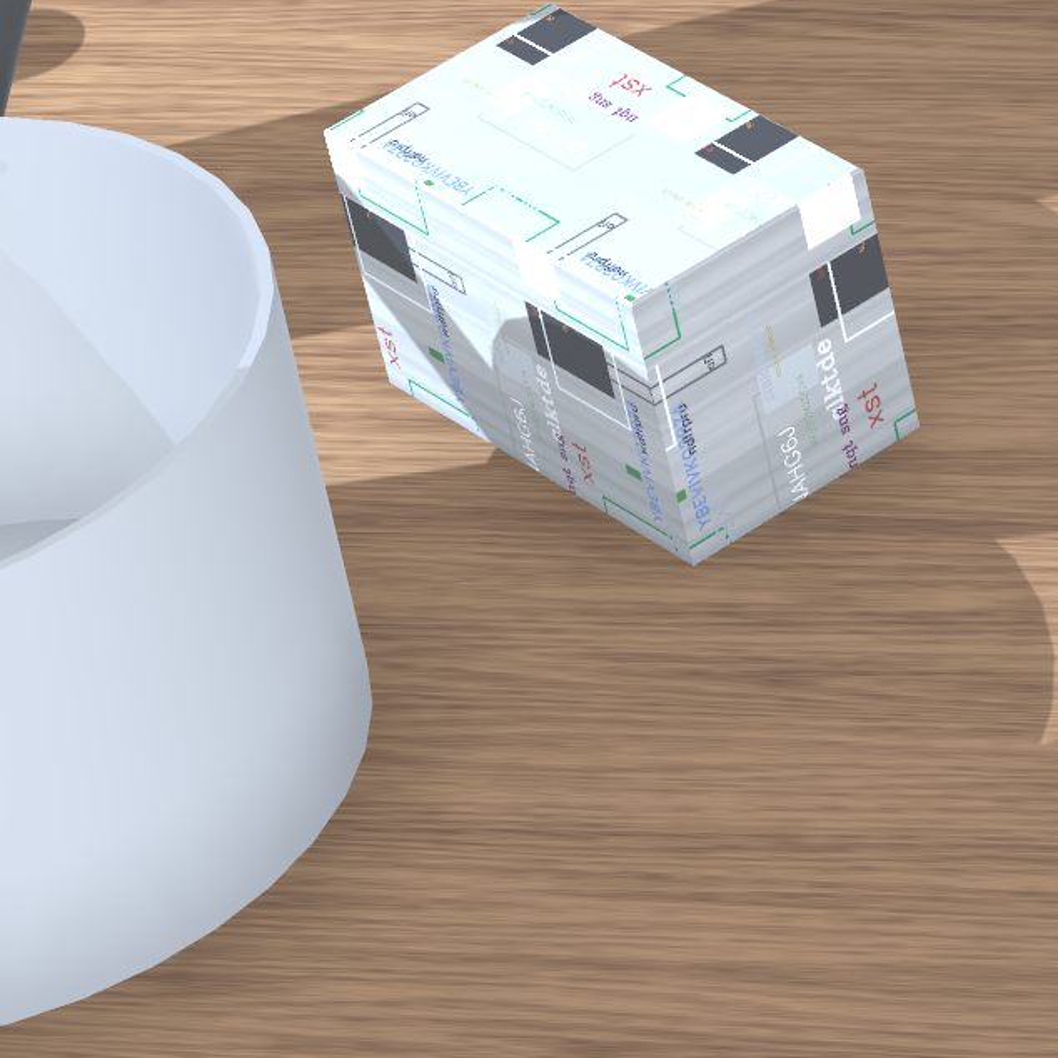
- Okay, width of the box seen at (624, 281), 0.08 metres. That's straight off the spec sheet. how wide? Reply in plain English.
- In reality, the box seen at (624, 281) is 0.08 metres wide.
